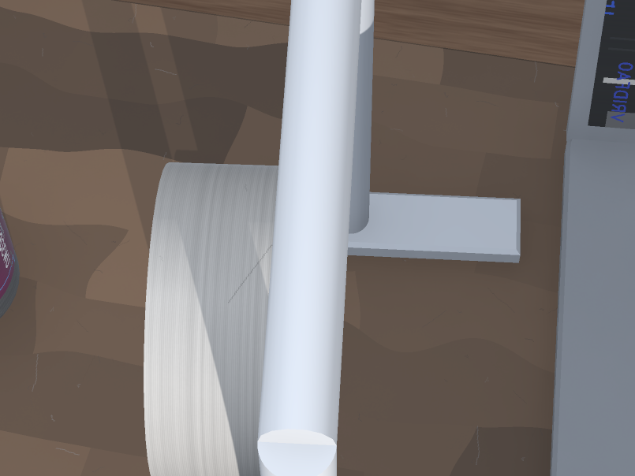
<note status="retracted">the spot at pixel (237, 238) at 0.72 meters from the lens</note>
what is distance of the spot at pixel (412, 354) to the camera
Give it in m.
0.877 meters.
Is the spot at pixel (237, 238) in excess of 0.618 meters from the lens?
No.
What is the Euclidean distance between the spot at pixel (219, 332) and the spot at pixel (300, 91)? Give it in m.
0.092 meters.
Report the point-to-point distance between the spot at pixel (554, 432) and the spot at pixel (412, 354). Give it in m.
0.076 meters.
